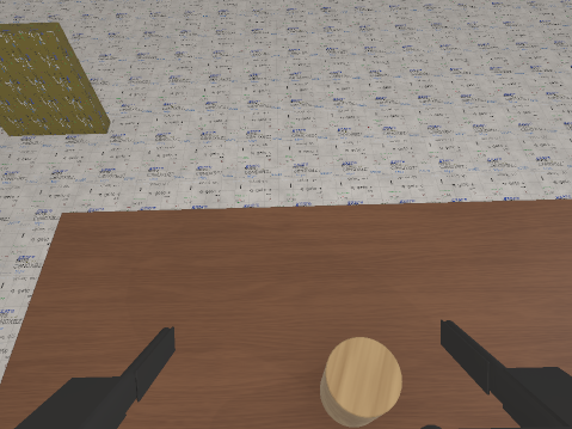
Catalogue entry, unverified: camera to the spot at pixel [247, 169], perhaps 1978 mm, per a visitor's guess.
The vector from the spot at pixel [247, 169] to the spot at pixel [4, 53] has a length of 951 mm.
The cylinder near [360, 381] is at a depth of 218 mm.
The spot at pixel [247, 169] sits 1576 mm from the camera.
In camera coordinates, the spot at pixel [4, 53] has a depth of 1364 mm.
